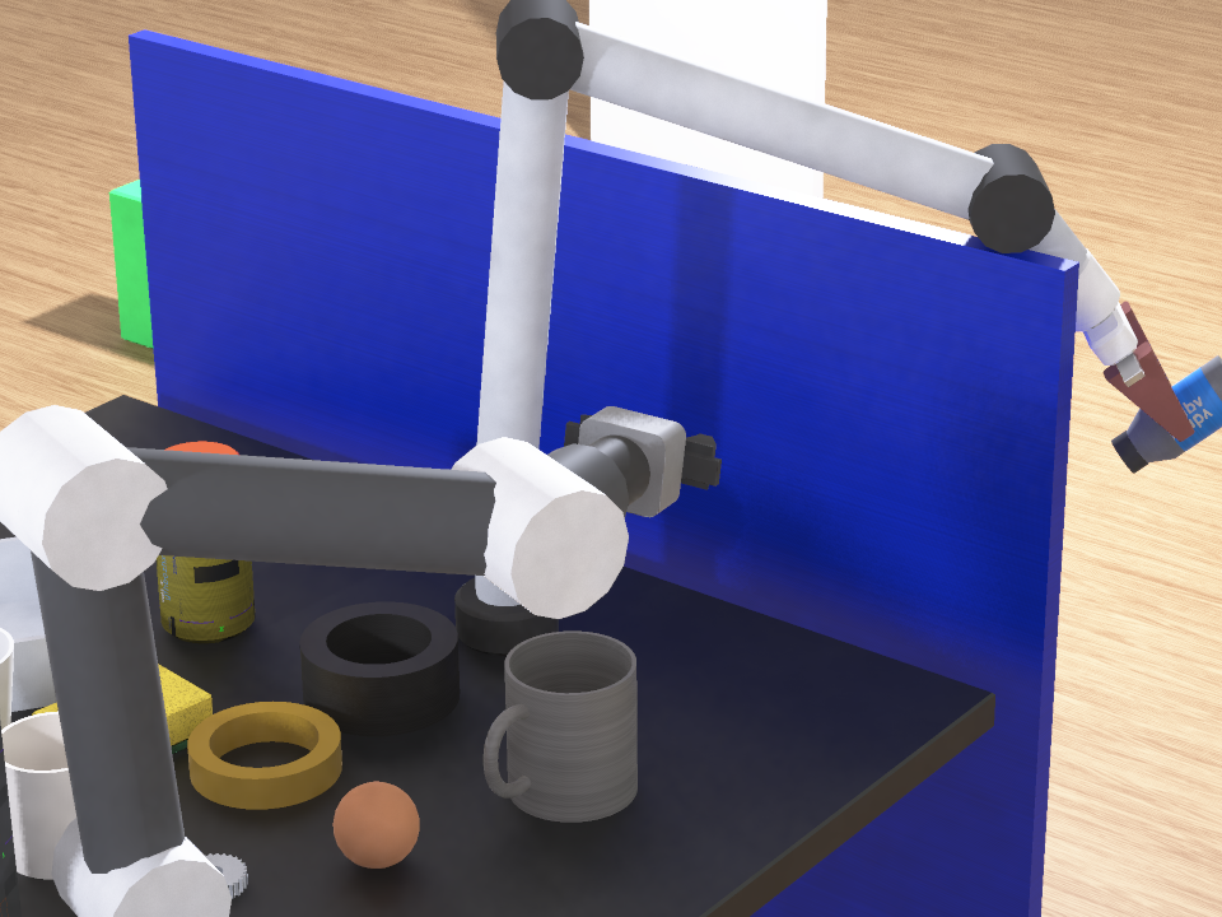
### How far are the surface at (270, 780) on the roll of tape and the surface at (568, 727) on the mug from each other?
0.21 m.

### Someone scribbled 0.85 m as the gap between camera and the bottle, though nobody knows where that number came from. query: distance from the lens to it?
2.24 m.

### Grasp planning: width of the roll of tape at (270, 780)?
0.1 m.

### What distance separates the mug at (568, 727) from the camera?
2.05 m.

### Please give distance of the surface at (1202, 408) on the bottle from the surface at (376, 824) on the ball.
0.69 m.

